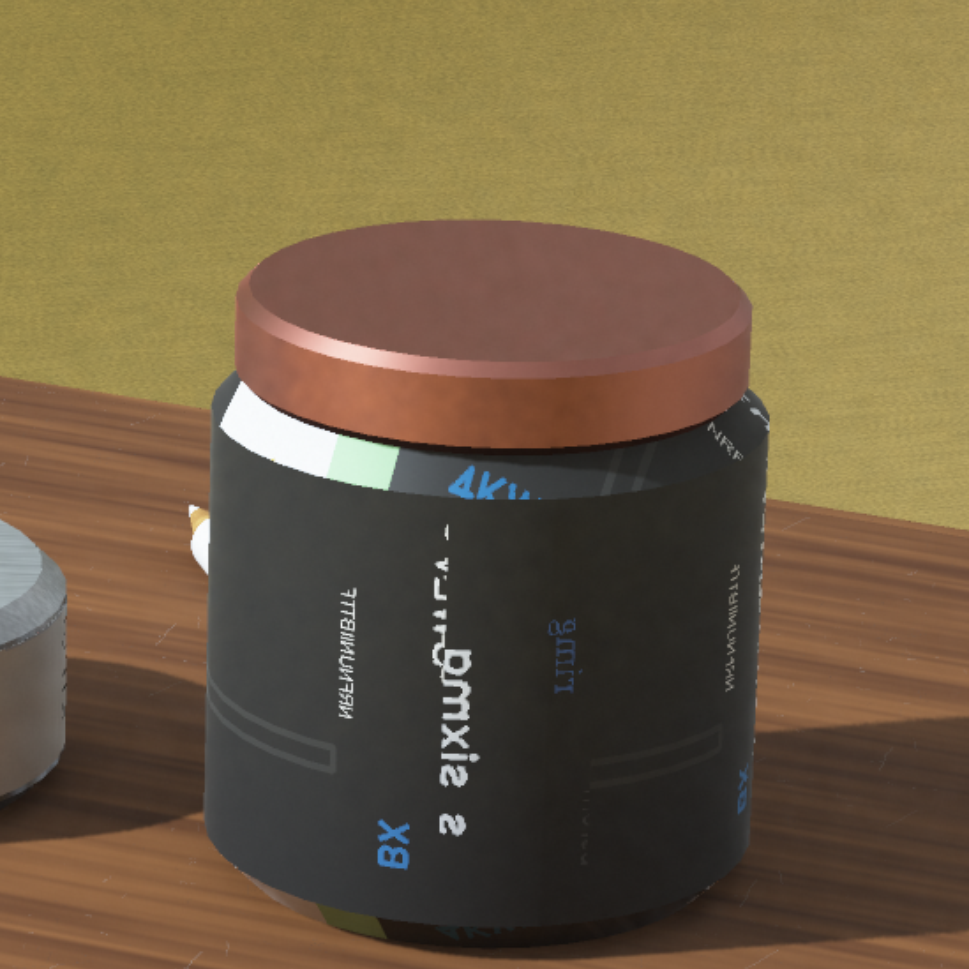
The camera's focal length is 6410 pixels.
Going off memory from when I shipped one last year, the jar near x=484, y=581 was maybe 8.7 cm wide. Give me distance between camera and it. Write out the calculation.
Physical size ≈ 8.6 cm
Opposite edges: (209, 578), (760, 588)
Apparent size = √((760 - 209)² + (588 - 578)²) = 551 px
Distance = focal length · physical size / apparent size = 6410 · 8.6 / 551 = 100.0 cm
